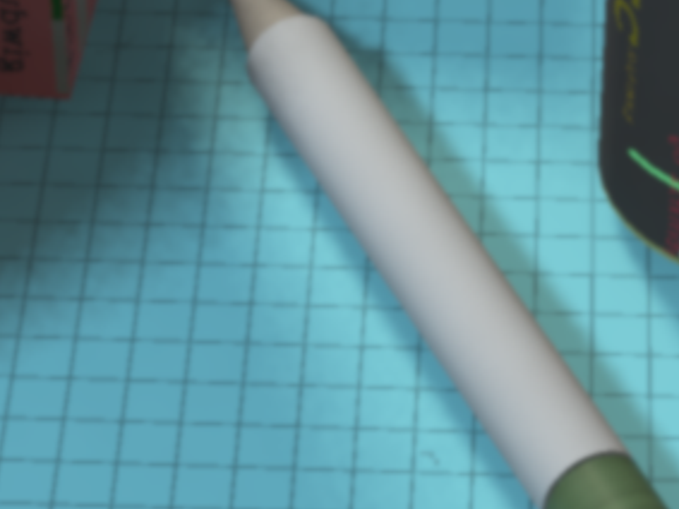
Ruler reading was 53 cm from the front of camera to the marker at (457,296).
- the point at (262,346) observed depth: 54.3 cm
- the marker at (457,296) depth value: 53 cm
